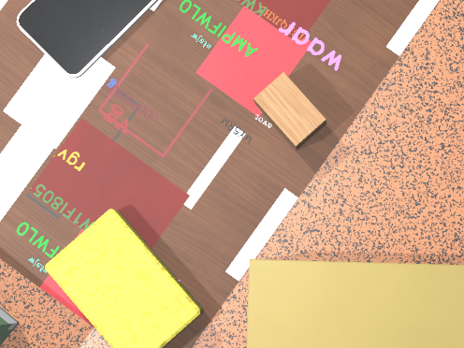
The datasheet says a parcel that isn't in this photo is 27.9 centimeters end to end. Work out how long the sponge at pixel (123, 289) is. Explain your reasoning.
Depth ~ 107.5 cm
Edge pixels: (78, 236), (169, 342)
Apparent size = sqrt((169 - 78)**2 + (342 - 236)**2) = 140 px
Focal length ~ 1450 px
Real size = depth * apparent size / focal length = 107.5 * 140 / 1450 = 10.4 cm
